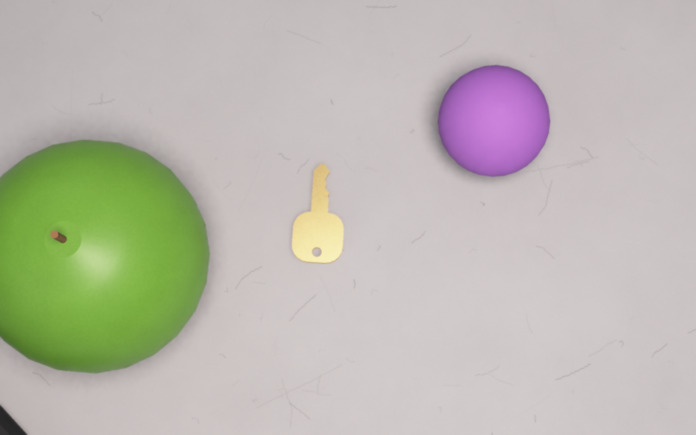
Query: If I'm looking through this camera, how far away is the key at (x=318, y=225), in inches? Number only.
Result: 16.2
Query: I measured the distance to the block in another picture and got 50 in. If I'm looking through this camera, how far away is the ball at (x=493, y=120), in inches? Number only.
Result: 14.9
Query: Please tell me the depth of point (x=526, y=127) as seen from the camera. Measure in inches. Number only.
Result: 15
